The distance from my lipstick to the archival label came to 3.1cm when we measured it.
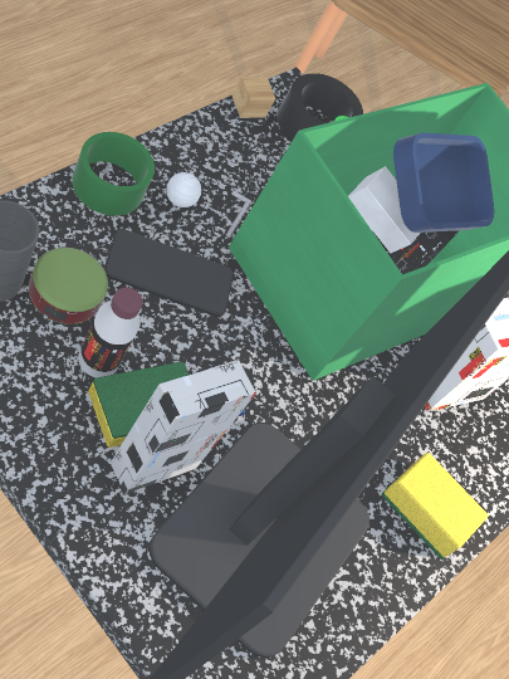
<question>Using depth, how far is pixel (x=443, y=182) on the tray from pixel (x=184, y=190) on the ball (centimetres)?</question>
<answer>30.7 centimeters or so.</answer>
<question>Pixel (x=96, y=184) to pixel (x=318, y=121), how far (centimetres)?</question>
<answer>Roughly 34.8 centimeters.</answer>
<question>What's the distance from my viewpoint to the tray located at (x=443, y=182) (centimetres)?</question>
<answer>The camera is 121.5 centimeters from the tray located at (x=443, y=182).</answer>
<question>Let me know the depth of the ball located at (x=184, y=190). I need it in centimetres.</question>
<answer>I'd estimate 124.5 centimeters.</answer>
